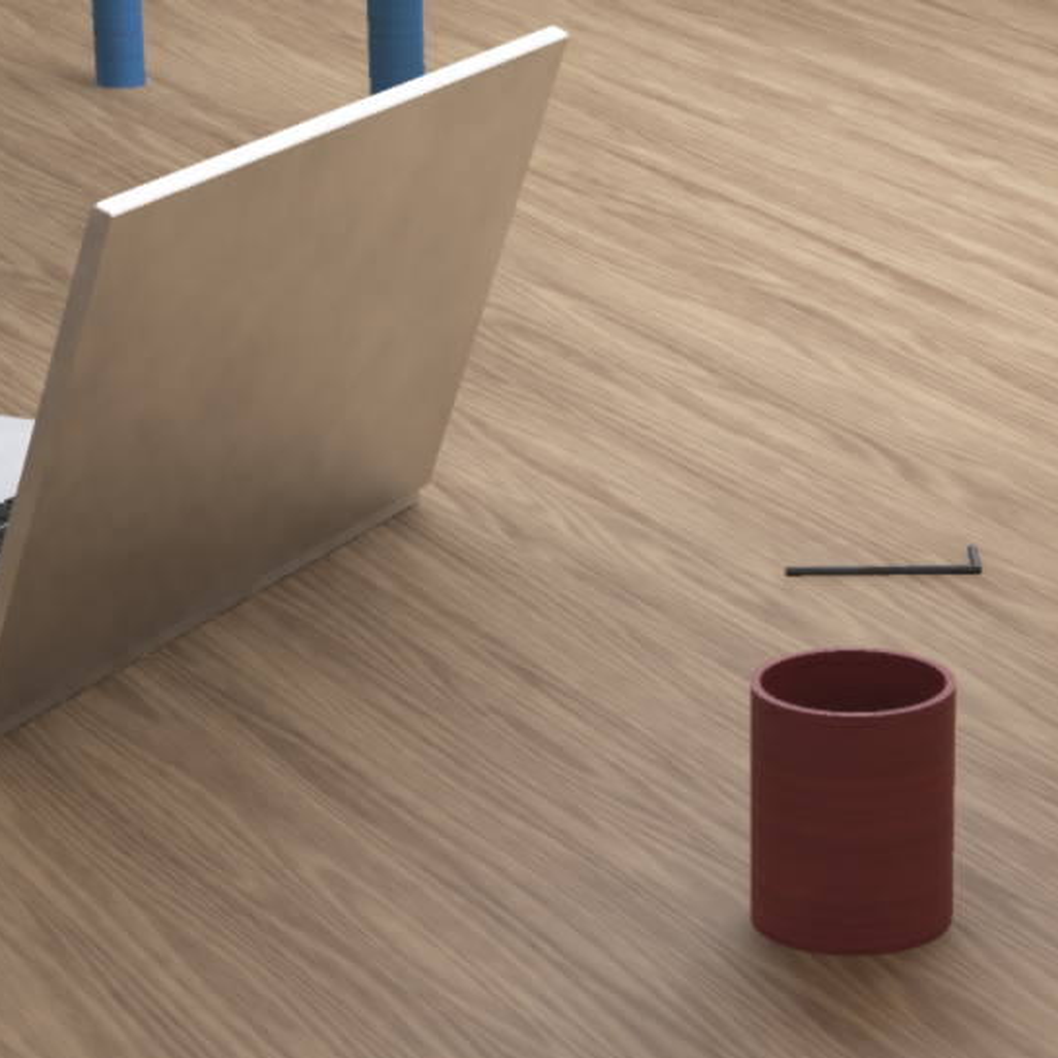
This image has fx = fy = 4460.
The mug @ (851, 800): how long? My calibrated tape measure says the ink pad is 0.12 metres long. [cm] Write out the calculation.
Distance: about 142.0 cm
Endpoints: (853, 647), (853, 956)
Size in the image = 956 - 647 = 309 px
True size = distance * size in the image / focal length = 142.0 * 309 / 4460 = 9.8 cm
